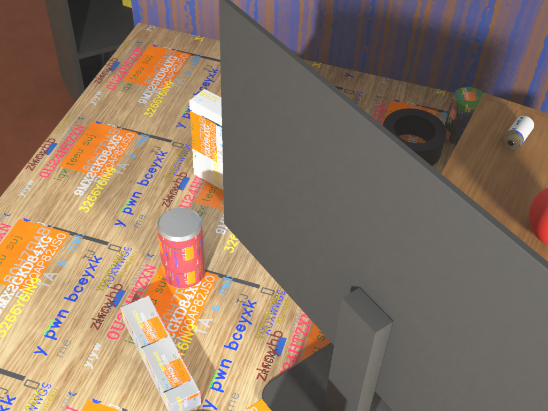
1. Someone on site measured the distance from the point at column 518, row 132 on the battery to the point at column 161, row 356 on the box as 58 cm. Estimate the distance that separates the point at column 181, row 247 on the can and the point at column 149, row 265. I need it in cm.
13
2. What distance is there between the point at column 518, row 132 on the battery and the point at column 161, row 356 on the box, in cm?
58
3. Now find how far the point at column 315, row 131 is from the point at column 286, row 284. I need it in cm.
29.6
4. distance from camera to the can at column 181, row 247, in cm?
110.1
